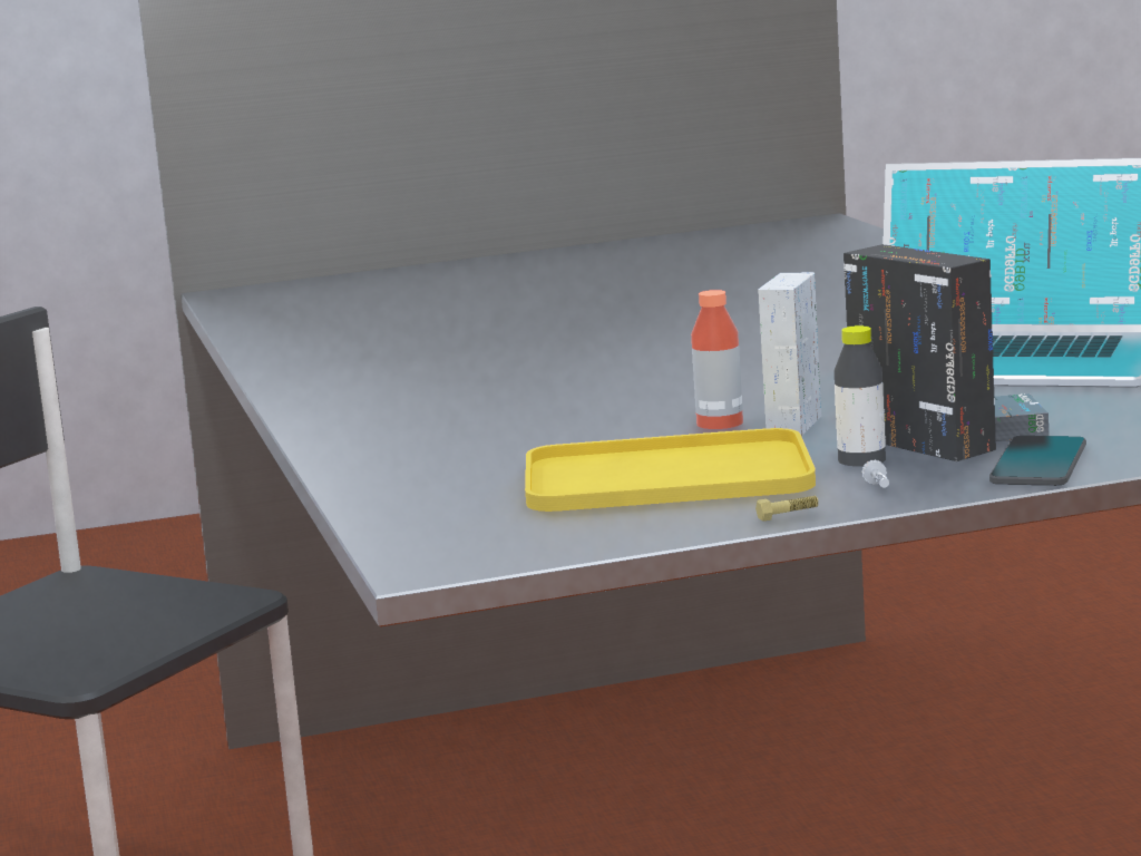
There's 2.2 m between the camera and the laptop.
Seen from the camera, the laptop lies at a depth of 2.2 m.
